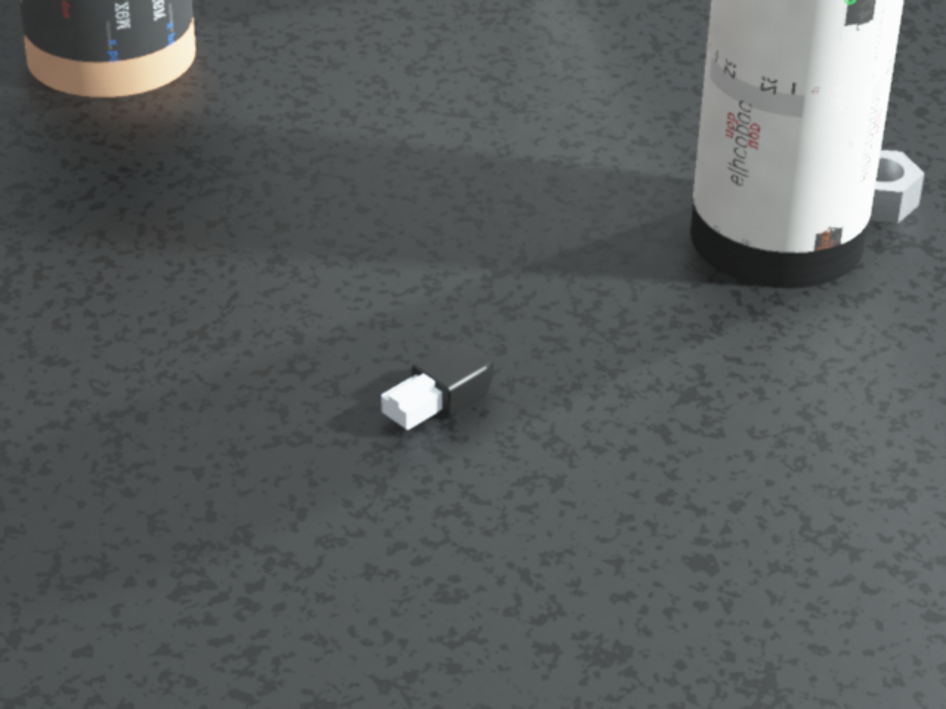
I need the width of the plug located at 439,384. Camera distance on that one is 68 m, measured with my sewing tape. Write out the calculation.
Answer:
68 m can't be right, so I'll go by the picture.
Depth ≈ 67.8 cm
Opposite edges: (421, 359), (453, 412)
Apparent size = √((453 − 421)² + (412 − 359)²) = 62 px
Focal length ≈ 2190 px
Physical size = depth × apparent size ÷ focal length = 67.8 × 62 ÷ 2190 = 1.9 cm
